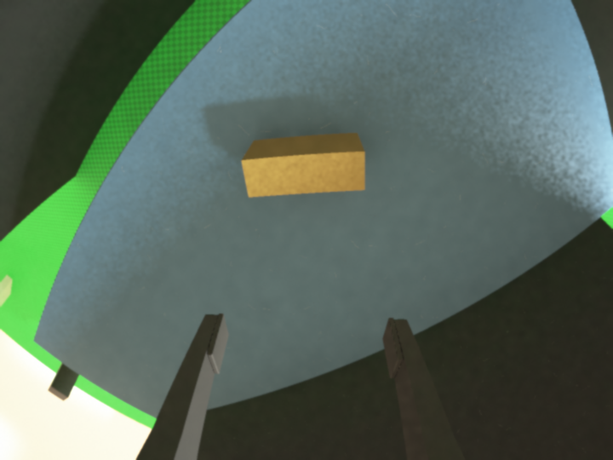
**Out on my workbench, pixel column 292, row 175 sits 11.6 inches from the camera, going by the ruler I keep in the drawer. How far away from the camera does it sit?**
11.6 inches

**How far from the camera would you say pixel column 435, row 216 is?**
15.2 inches

